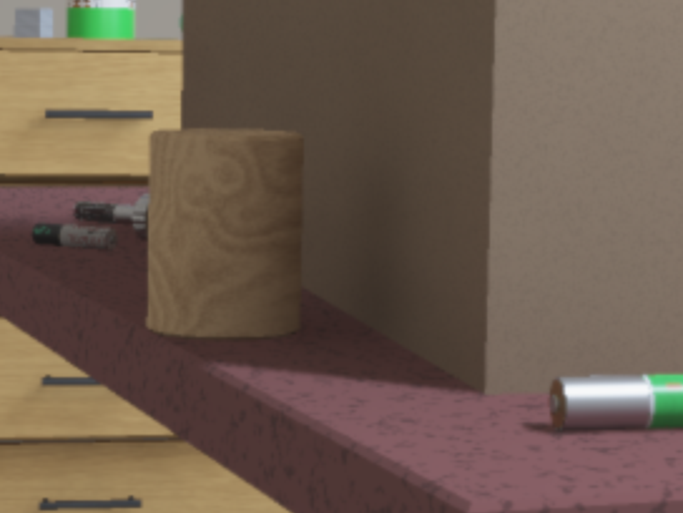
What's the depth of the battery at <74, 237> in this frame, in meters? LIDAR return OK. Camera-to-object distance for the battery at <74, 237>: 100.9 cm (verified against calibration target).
1.009
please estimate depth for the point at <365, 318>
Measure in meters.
0.771
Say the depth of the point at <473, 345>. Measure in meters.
0.637
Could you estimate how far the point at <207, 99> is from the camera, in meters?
1.113
